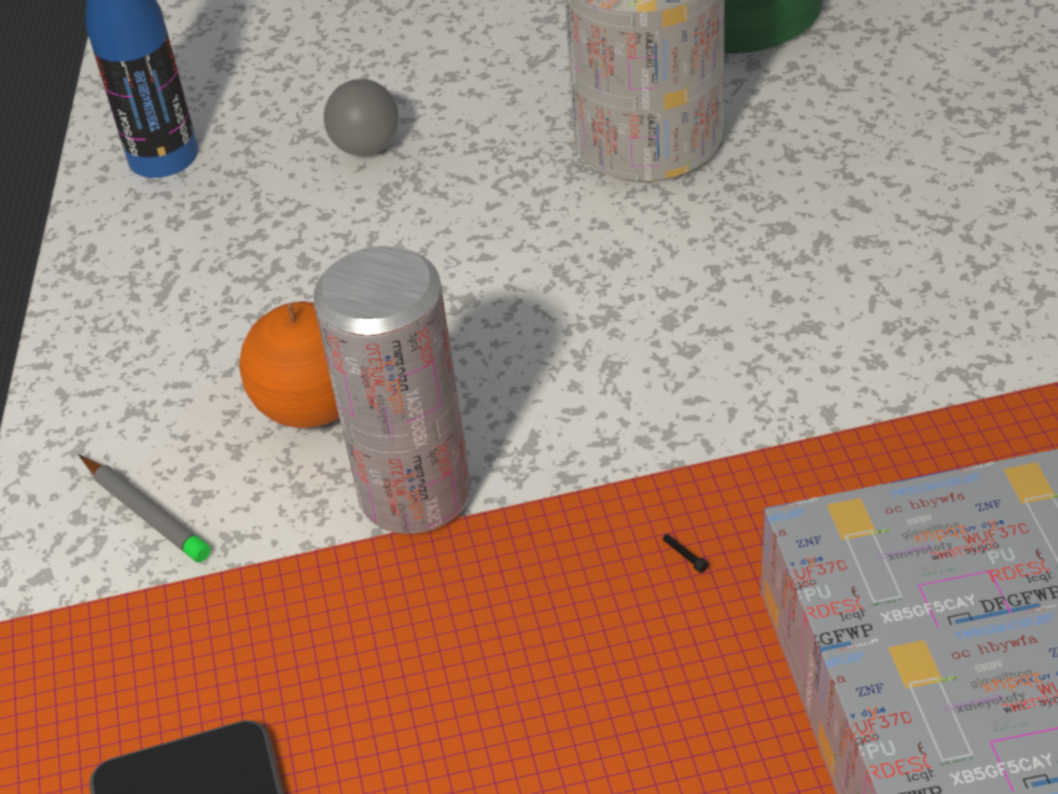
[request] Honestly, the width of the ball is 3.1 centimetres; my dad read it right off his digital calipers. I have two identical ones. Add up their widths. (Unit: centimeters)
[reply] 6.2
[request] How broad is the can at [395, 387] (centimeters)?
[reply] 3.8
